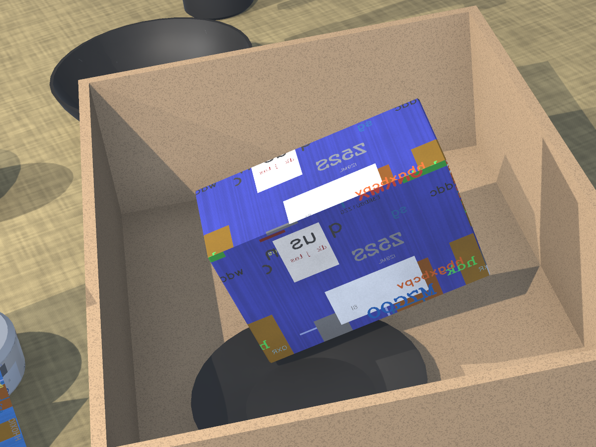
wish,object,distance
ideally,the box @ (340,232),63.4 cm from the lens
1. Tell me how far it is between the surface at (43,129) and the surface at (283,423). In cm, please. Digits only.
58.7
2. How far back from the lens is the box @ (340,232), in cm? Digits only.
76.8
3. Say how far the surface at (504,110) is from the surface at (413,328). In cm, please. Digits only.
17.2
